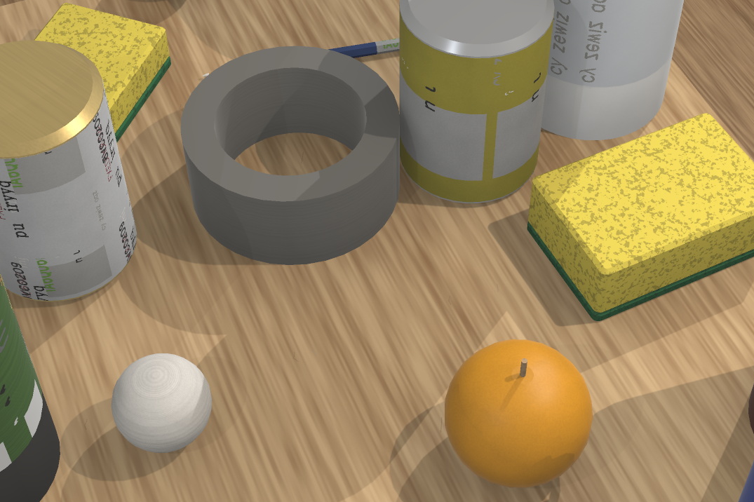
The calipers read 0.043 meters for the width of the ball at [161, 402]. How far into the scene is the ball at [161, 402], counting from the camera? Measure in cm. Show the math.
True span = 4.3 cm (given)
Edges: (125, 438), (196, 367)
Span in pixels = √((196 − 125)² + (438 − 367)²) = 100 px
Focal length ≈ 1370 px
Distance = focal length × true span ÷ span in pixels = 1370 × 4.3 ÷ 100 = 58.9 cm
